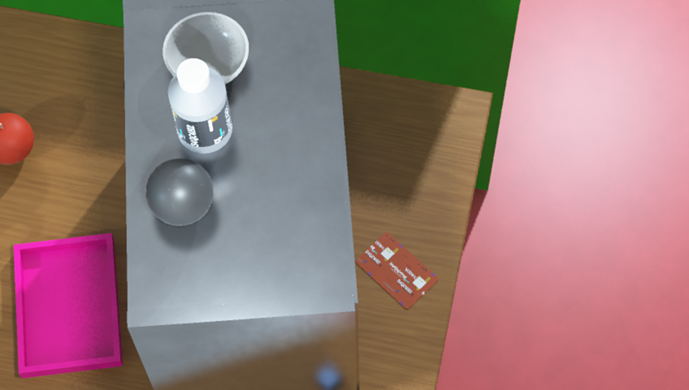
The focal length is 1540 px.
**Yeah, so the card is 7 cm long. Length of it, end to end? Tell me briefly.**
The overall length of the card works out to 7 cm.

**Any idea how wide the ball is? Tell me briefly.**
The true width of the ball is 5 cm.

